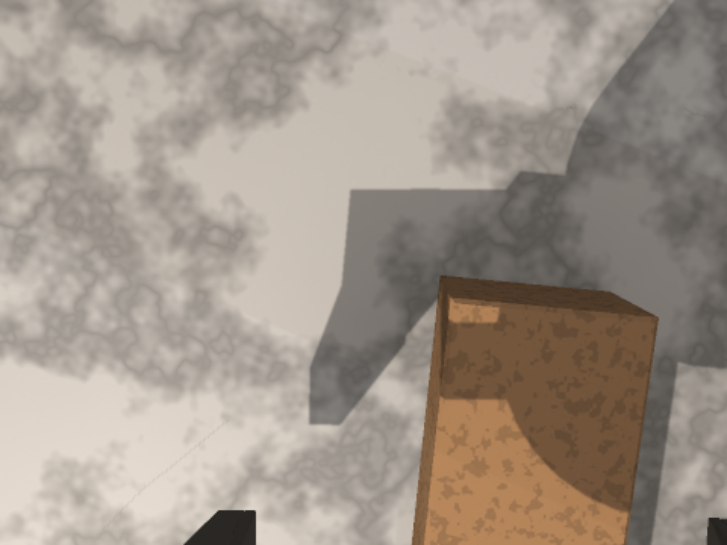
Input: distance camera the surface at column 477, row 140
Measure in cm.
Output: 15.7 cm.
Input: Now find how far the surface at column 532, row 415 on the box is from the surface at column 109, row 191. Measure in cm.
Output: 9.7 cm.
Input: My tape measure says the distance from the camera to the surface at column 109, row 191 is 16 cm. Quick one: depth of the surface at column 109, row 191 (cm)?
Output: 16 cm.
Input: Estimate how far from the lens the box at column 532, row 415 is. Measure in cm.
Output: 13.1 cm.
